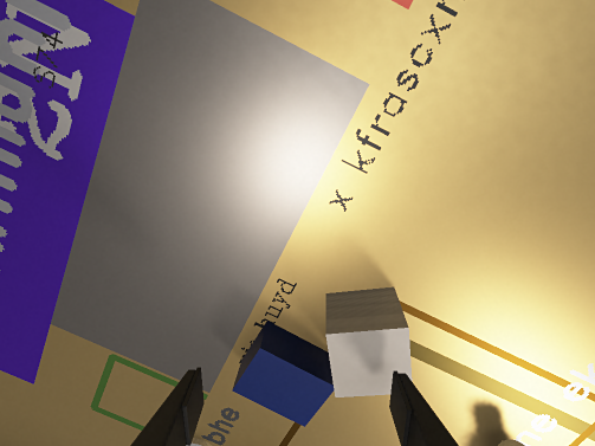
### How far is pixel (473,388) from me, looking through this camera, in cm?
about 17.5 centimetres

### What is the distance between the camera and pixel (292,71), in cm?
about 13.5 centimetres

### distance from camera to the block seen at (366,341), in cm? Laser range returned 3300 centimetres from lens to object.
3300 centimetres can't be right. It looks like about 13.5 centimetres.

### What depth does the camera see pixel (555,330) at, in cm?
about 16.2 centimetres

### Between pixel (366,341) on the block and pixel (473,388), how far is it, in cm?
about 7.9 centimetres

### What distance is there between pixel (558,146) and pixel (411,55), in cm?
about 6.4 centimetres

